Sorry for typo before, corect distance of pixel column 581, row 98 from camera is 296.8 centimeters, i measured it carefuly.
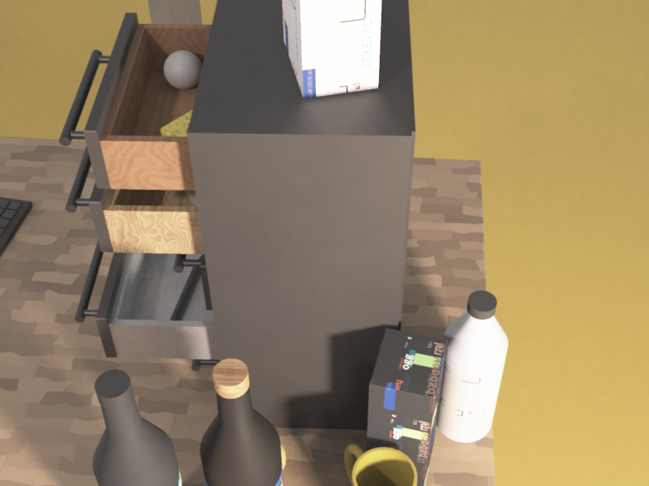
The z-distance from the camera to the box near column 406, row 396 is 95.6 centimeters.
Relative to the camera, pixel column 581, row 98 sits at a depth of 296.8 centimeters.
